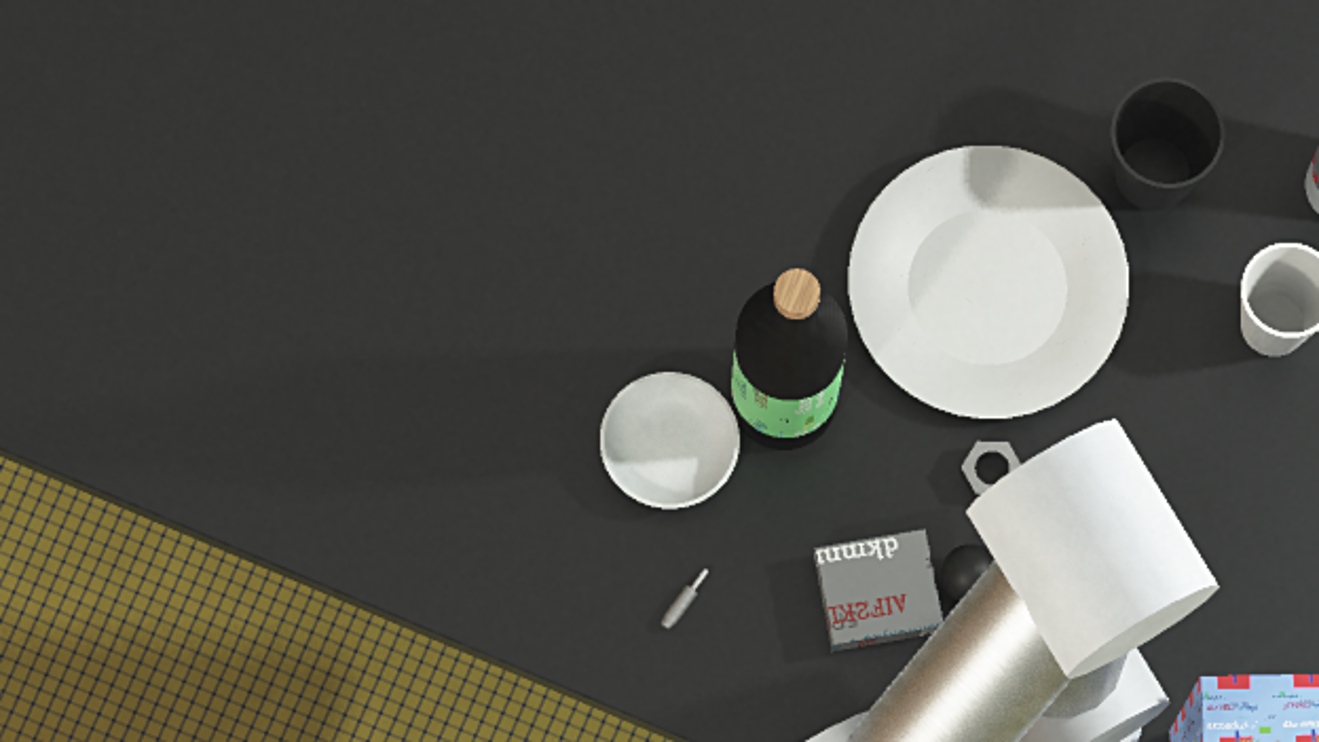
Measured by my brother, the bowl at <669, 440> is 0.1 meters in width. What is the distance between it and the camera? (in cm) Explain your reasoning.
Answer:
Real size ≈ 10.0 cm, as given
Edge pixels: (601, 439), (738, 439)
Apparent size = 738 − 601 = 137 px
Focal length ≈ 5430 px
Distance from the camera = focal length × real size ÷ apparent size = 5430 × 10.0 ÷ 137 = 396.4 cm
